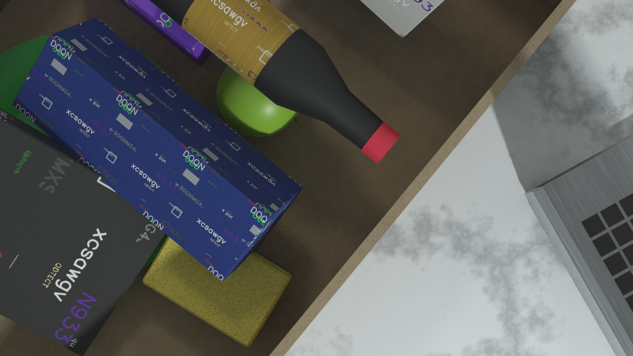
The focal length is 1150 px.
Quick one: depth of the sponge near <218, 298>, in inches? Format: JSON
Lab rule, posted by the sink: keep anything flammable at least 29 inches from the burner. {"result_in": 37.9}
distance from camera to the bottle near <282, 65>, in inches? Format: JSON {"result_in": 35.2}
